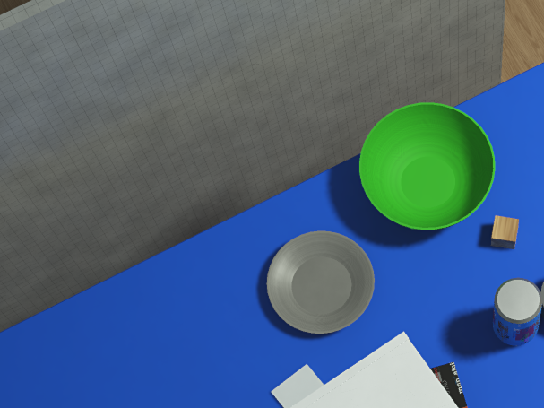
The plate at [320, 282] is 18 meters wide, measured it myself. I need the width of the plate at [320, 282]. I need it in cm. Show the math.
18 meters can't be right, so I'll go by the picture.
Depth: about 242.4 cm
Opposite edges: (283, 319), (357, 245)
Span in the image = sqrt((357 - 283)^2 + (319 - 245)^2) = 105 px
Focal length: about 1690 px
Actual span = depth * span in the image / focal length = 242.4 * 105 / 1690 = 15.1 cm
